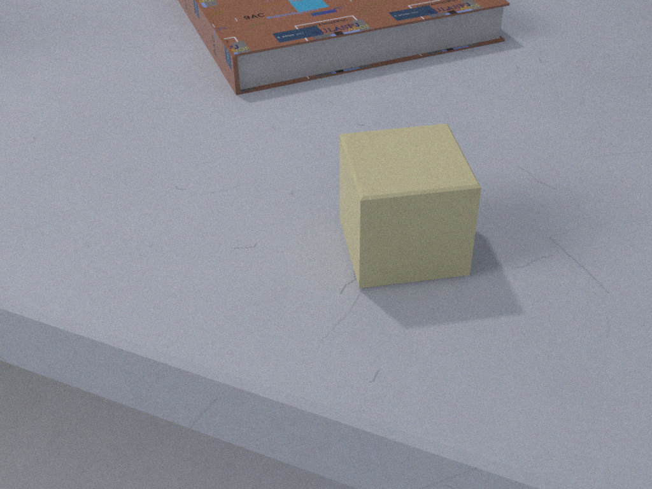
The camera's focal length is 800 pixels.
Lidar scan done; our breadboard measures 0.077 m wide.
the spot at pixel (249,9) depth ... 0.34 m
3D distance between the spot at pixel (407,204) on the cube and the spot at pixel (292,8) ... 0.16 m
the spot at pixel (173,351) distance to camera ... 0.22 m
